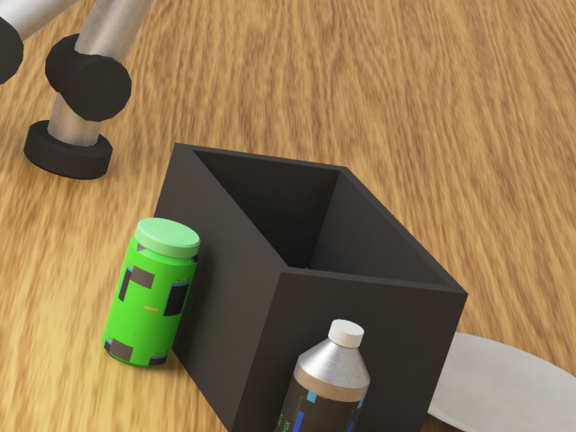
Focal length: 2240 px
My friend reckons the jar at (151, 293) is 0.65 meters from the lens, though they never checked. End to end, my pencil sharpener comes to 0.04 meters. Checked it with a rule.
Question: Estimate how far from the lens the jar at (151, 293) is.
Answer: 2.14 meters, roughly.

